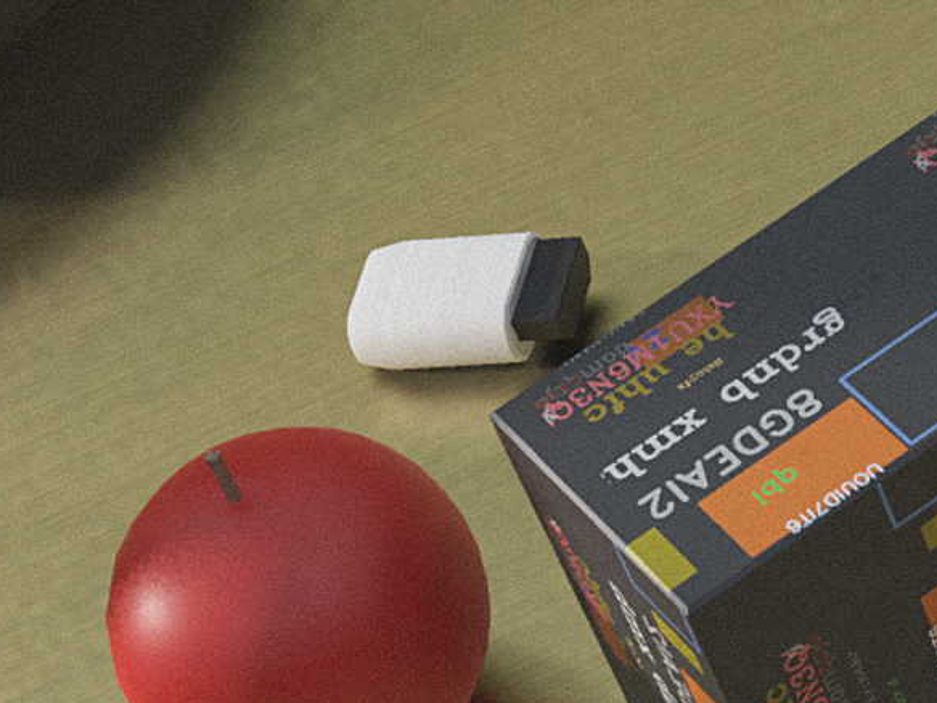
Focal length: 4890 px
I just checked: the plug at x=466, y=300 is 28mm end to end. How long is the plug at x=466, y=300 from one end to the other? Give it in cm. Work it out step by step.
Real size = 2.8 cm, as given
Answer: 2.8 cm
